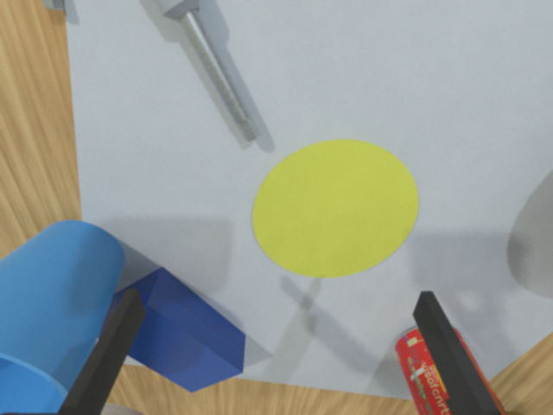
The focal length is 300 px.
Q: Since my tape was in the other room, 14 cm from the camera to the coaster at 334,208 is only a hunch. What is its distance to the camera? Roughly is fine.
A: The coaster at 334,208 is at a depth of 17 cm.
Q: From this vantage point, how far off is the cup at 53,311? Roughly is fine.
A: The depth at the cup at 53,311 is 13 cm.
